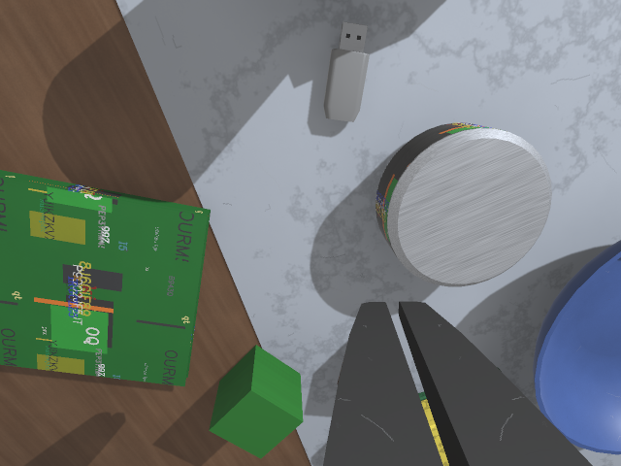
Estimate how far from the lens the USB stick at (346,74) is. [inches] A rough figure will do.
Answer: 7
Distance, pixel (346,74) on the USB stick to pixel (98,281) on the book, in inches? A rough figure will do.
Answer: 7
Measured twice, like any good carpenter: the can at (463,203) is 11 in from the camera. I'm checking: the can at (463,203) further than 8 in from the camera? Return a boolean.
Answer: true
